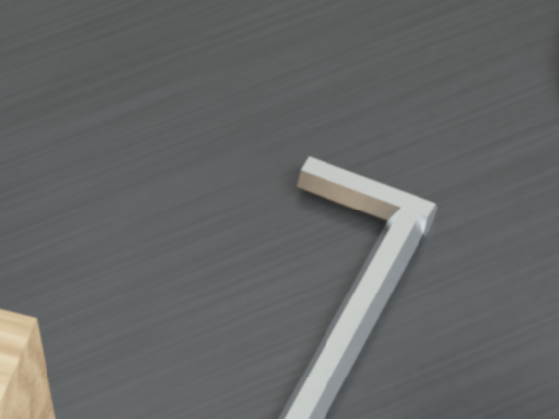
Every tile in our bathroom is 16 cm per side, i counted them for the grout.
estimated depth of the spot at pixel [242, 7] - 39.2 cm.
